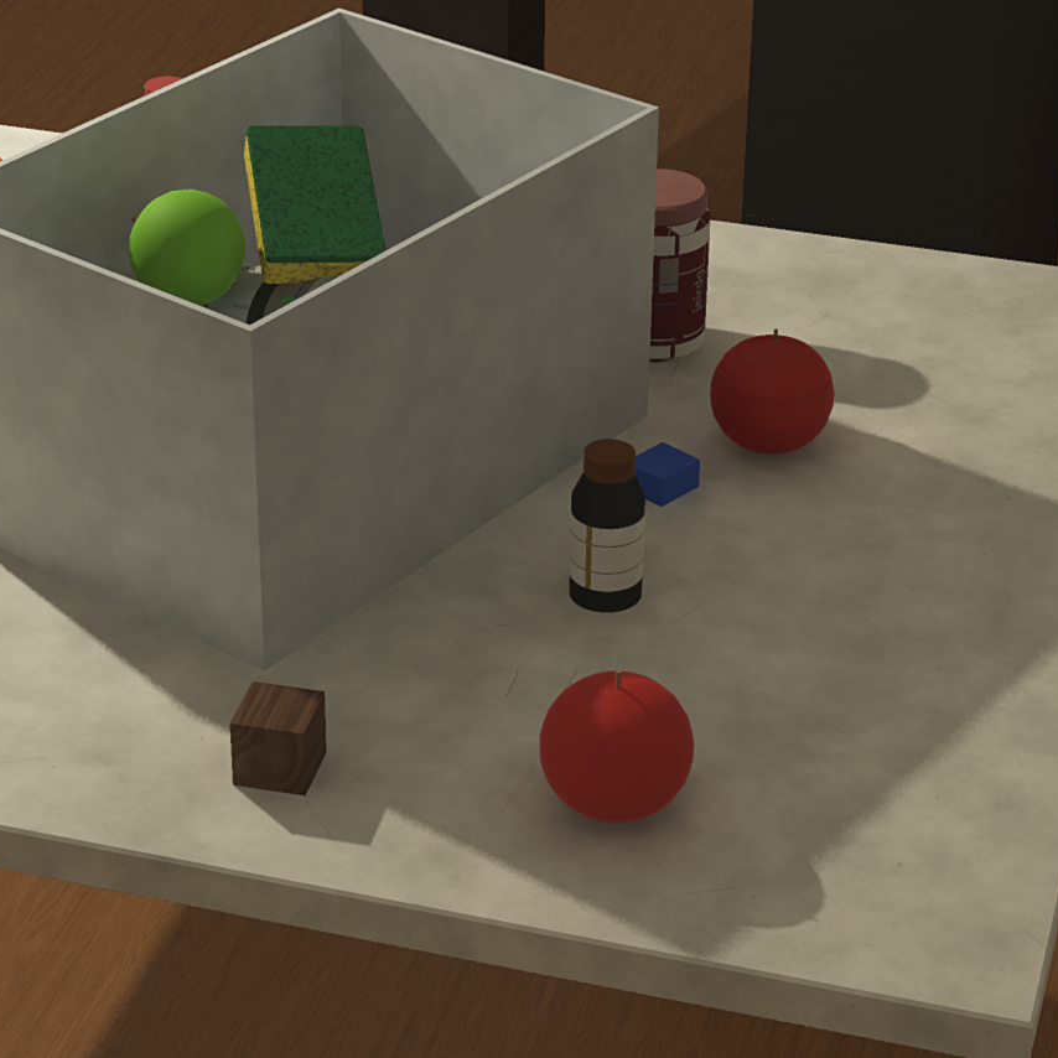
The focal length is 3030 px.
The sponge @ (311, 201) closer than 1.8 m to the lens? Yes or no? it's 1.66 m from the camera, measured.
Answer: Yes
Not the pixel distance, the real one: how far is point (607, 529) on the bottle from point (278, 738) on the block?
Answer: Approximately 0.23 m
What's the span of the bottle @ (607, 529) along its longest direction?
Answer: Approximately 0.09 m
